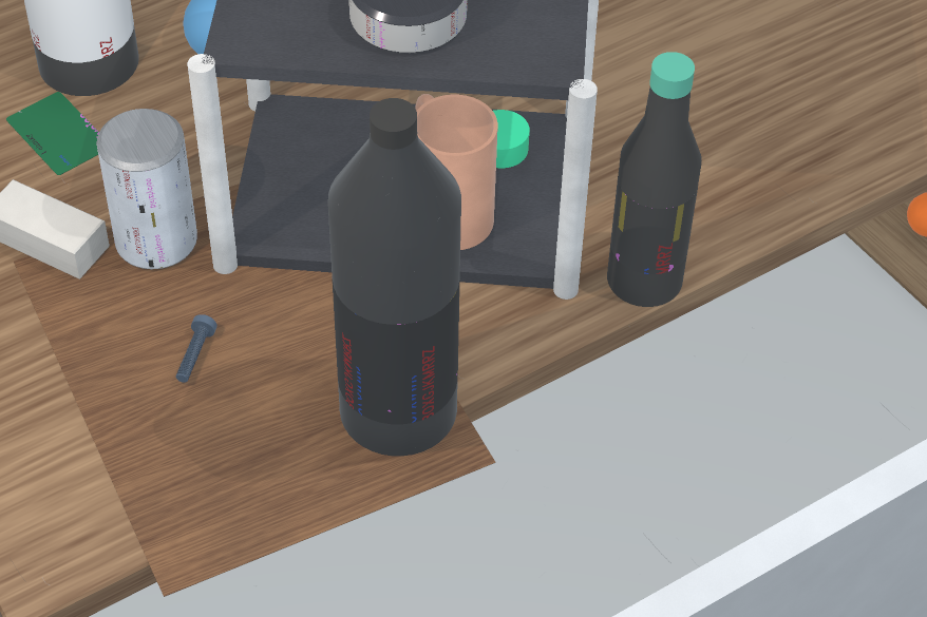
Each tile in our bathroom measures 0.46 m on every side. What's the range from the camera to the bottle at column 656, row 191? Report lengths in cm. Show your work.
Physical size ~ 5.8 cm
Opposite edges: (618, 173), (697, 185)
Size in the image = sqrt((697 - 618)**2 + (185 - 173)**2) = 80 px
Focal length ~ 1920 px
Distance from the camera = focal length * physical size / size in the image = 1920 * 5.8 / 80 = 139.2 cm
